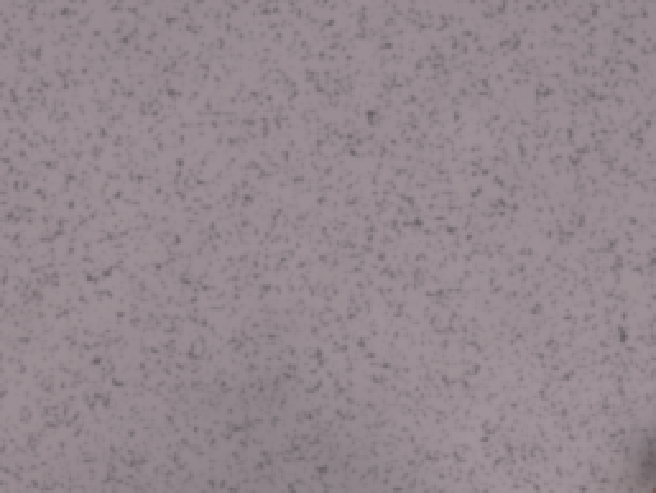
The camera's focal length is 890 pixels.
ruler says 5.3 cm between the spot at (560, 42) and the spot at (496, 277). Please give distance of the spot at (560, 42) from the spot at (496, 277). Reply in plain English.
The straight-line distance between the spot at (560, 42) and the spot at (496, 277) is 5.3 cm.

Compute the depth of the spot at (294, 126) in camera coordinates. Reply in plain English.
The z-distance from the camera to the spot at (294, 126) is 20 cm.

